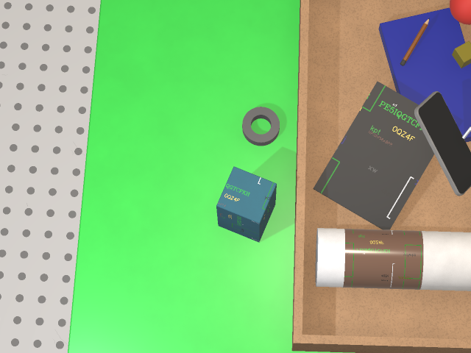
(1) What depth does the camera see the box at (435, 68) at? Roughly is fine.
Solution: 227 cm.
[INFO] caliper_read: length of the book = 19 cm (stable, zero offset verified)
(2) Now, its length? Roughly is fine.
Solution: 19 cm.
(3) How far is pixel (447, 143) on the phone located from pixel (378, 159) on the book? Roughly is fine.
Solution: 11 cm.
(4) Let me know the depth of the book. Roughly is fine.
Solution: 217 cm.
